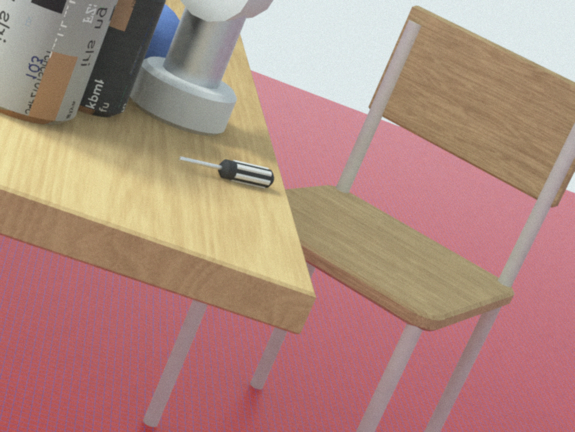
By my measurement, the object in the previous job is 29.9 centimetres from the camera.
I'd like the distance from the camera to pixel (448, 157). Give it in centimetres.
566.2
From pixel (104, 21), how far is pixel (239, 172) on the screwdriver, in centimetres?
14.7
